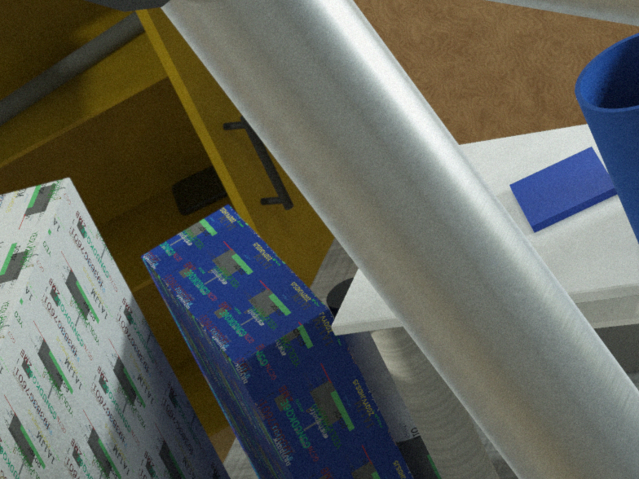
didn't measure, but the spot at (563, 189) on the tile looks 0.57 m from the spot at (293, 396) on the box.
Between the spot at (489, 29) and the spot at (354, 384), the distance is 0.46 m.
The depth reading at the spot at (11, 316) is 1.75 m.
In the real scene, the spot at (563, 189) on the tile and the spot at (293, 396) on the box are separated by 0.2 m, point to point.
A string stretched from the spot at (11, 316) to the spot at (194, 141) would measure 2.07 m.
